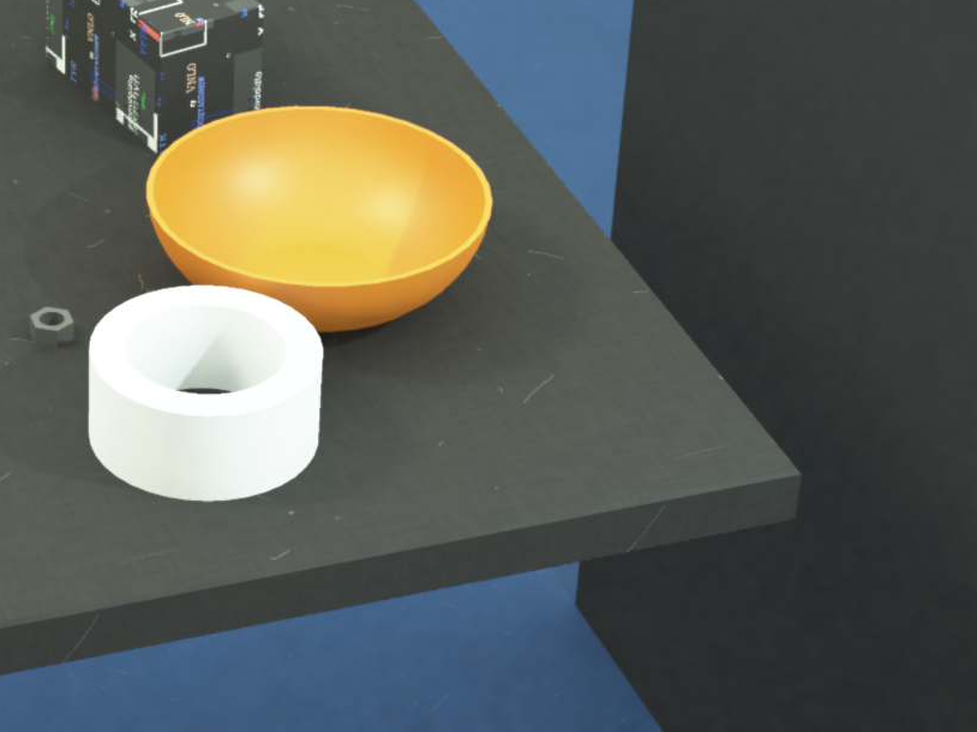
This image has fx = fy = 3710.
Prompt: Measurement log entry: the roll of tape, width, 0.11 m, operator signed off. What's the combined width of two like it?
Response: That comes to 0.22 m.

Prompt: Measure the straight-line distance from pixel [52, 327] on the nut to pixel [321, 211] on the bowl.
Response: It comes to 0.18 m.

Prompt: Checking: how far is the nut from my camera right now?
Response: Depth: 1.87 m.

